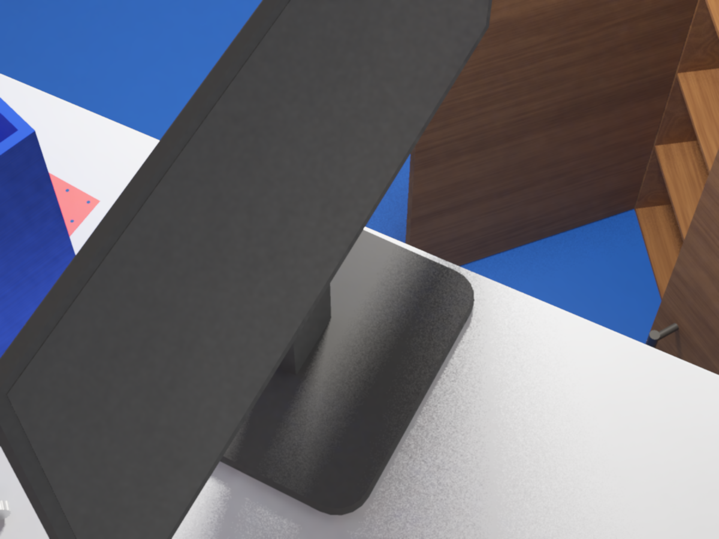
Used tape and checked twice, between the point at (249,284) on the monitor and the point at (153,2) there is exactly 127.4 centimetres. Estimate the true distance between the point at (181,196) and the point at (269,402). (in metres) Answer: 0.326
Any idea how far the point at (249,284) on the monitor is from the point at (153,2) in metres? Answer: 1.274
